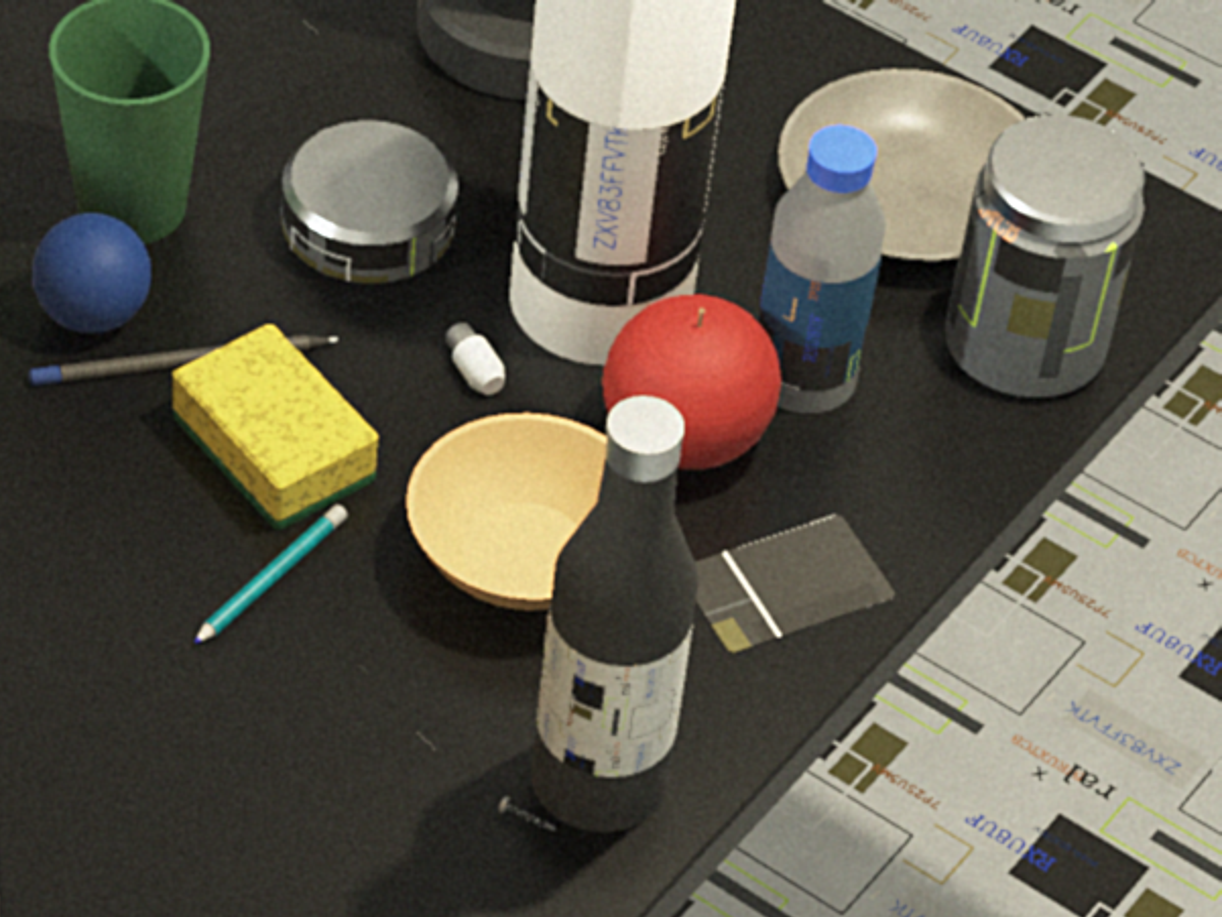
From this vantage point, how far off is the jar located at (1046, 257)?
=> 186 cm.
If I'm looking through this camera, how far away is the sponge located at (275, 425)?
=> 188 cm.
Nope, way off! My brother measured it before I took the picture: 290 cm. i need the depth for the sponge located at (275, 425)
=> 290 cm.
